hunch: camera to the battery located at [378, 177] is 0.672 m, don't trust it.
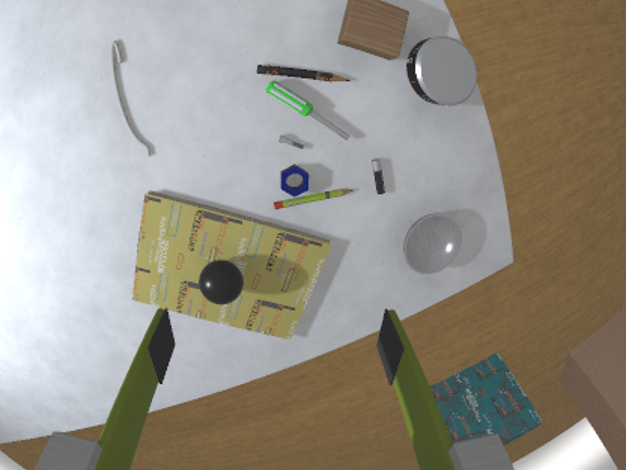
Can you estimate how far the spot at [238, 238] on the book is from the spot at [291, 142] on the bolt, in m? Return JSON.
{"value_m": 0.136}
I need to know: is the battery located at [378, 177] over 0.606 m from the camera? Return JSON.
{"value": false}
